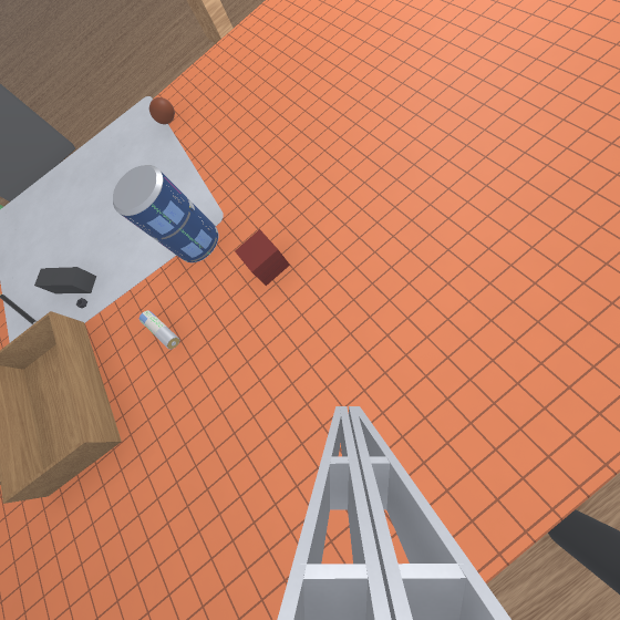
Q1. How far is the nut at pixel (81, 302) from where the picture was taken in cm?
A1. approx. 52 centimeters

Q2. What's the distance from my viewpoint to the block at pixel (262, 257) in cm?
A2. approx. 40 centimeters

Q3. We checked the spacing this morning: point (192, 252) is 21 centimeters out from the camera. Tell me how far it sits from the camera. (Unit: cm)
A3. 21 centimeters

